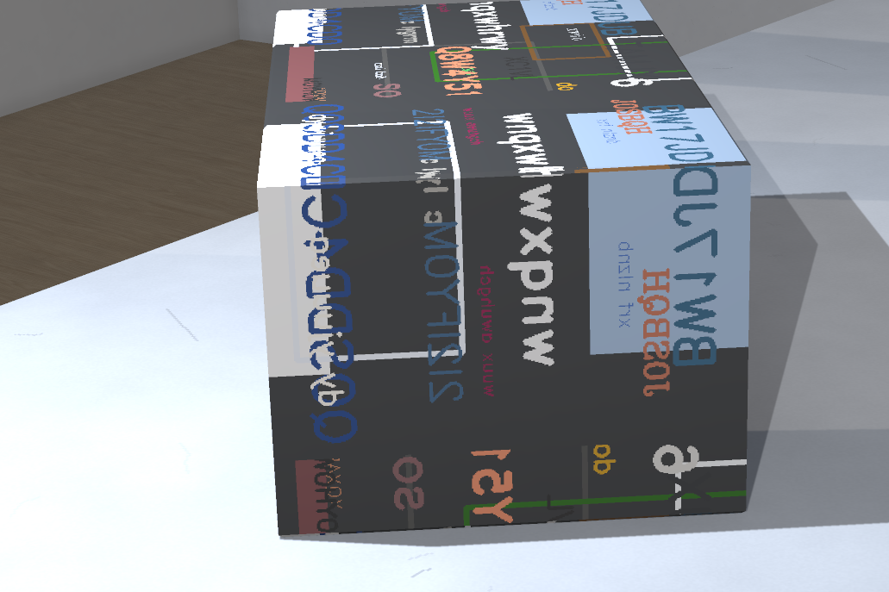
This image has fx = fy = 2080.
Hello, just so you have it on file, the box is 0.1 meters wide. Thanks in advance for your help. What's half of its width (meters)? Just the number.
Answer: 0.05
